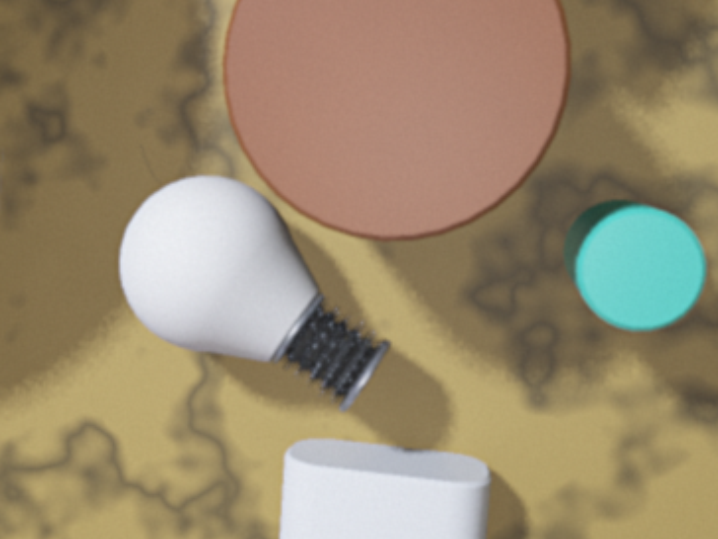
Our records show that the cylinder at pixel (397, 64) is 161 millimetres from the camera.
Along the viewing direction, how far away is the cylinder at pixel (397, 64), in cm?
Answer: Using the given value, 16.1 cm.
